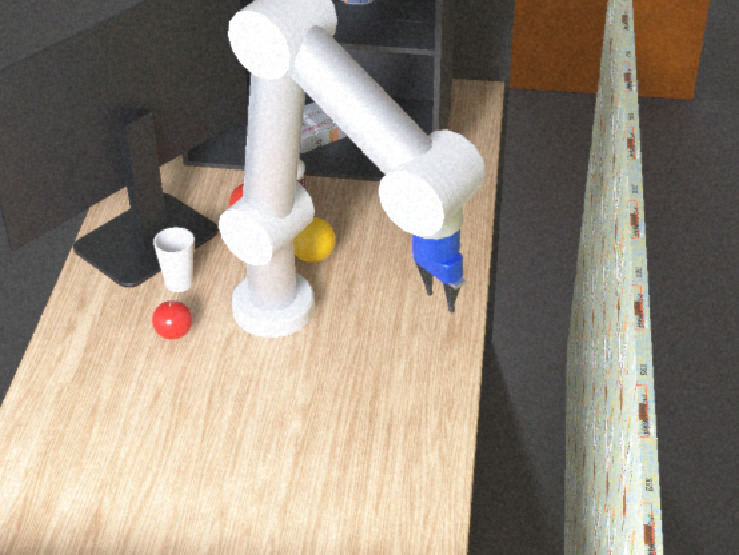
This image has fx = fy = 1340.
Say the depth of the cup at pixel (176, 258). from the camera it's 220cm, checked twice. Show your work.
Distance from the camera ≈ 220.0 cm (from the question)
No estimate is needed, so the answer is 220.0 cm.
